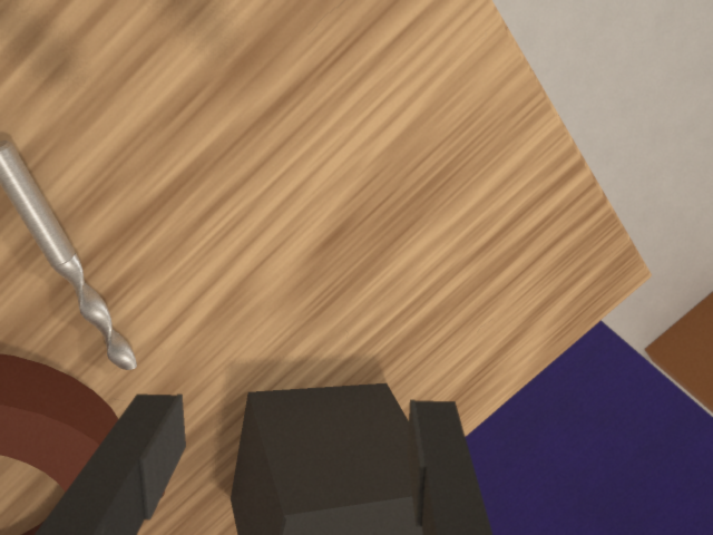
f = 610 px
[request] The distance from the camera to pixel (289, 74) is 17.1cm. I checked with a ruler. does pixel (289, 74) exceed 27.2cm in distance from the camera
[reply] No
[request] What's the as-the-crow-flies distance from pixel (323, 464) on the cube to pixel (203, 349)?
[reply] 5.6cm
